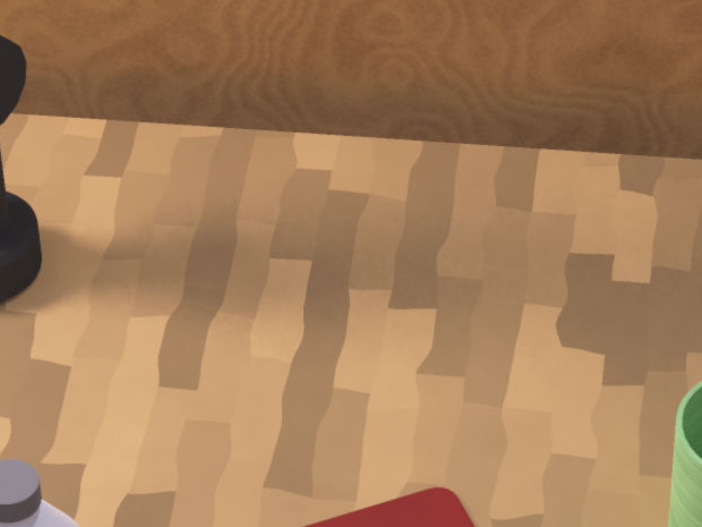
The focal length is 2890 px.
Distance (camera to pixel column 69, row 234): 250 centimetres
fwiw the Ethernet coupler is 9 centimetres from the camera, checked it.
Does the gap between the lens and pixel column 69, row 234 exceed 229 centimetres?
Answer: yes
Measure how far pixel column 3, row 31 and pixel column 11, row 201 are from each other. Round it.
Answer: about 24 centimetres
